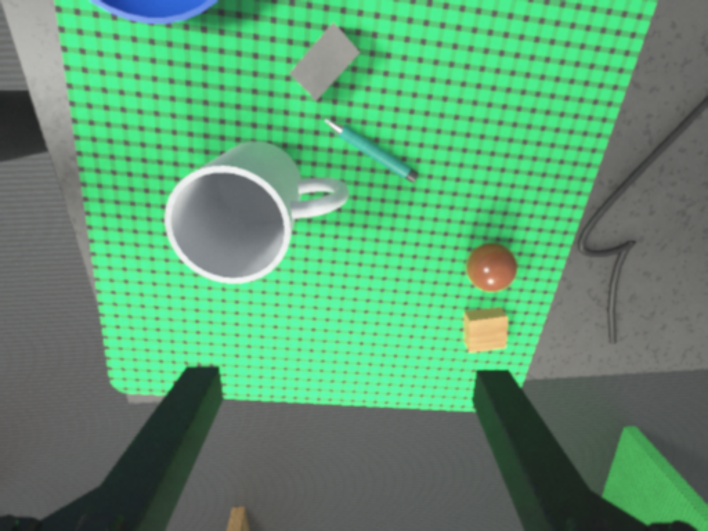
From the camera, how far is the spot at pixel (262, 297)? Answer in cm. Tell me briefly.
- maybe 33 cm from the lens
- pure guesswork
Looks like 37 cm.

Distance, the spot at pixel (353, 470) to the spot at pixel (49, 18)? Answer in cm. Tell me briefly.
Approximately 148 cm.

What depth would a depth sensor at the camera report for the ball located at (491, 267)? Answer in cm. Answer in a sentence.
It's 33 cm away.

